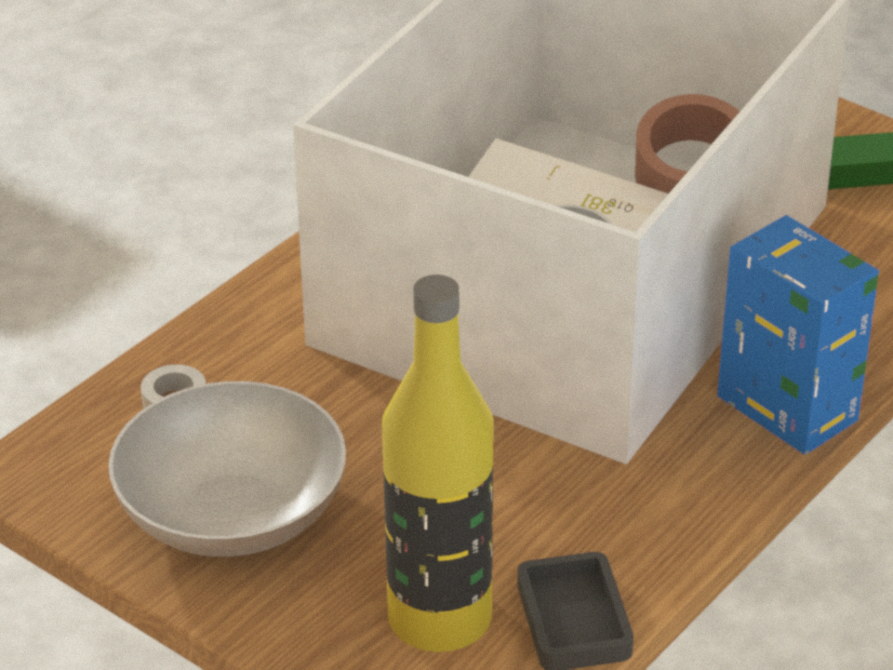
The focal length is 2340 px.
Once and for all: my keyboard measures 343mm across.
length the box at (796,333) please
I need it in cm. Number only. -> 17
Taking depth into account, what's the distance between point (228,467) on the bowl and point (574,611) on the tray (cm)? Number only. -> 31
